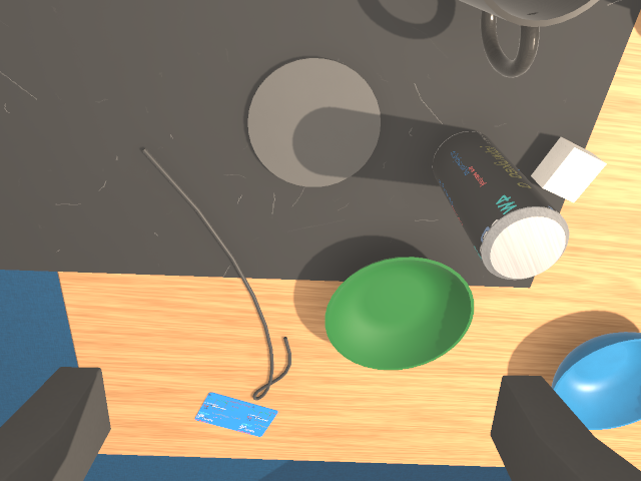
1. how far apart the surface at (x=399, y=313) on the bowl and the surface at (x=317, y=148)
about 19.6 cm
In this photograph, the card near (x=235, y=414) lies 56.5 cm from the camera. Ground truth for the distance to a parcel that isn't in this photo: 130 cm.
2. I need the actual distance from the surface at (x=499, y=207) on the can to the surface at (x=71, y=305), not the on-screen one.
about 40.3 cm
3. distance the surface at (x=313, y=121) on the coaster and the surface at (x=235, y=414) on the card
about 36.8 cm
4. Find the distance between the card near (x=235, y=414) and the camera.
56.5 cm
